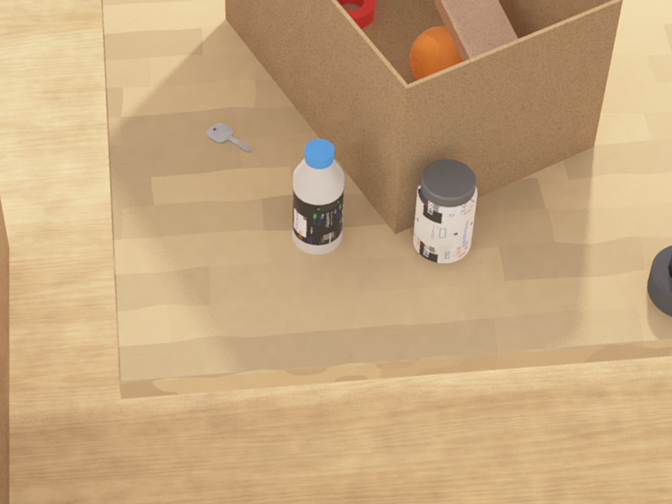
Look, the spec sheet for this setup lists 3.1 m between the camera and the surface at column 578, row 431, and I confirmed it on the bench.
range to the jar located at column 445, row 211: 2.12 m
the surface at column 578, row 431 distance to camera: 3.1 m
